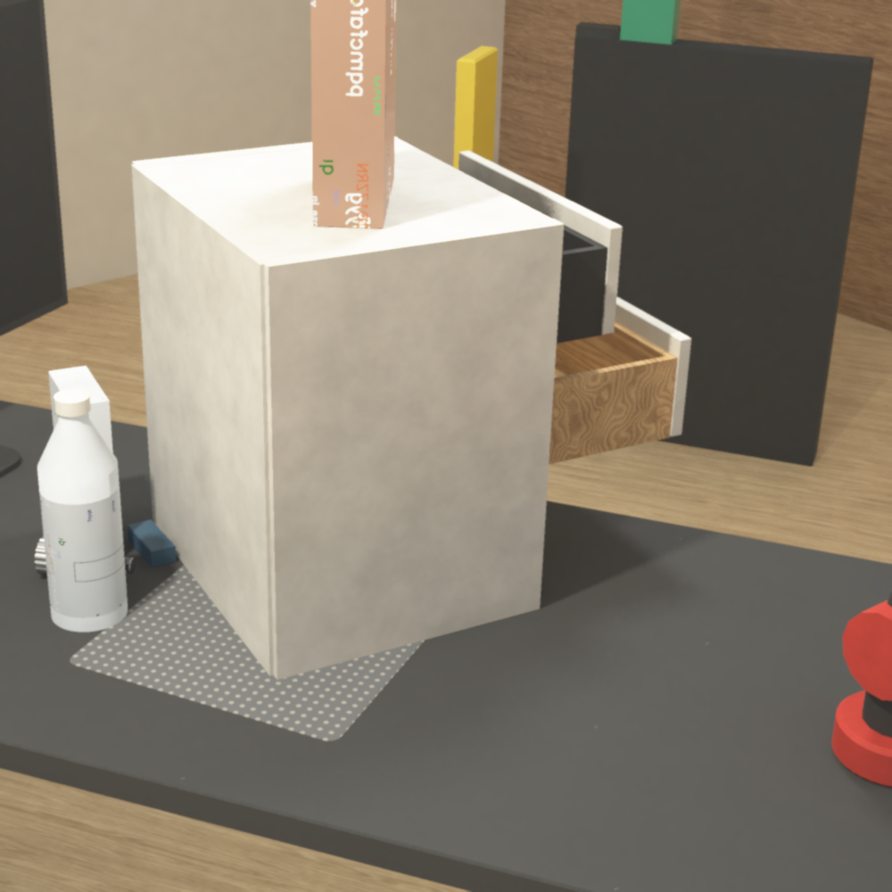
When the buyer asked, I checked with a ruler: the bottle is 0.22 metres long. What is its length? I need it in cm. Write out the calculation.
True size = 22.0 cm (given)
Answer: 22.0 cm
